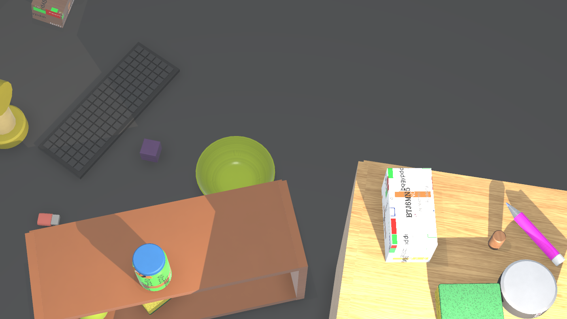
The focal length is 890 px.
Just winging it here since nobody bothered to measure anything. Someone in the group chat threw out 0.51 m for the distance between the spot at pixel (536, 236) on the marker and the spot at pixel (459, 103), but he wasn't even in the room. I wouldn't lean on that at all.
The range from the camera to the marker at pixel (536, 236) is 1.39 m.
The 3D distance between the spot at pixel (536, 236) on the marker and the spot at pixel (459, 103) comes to 0.79 m.
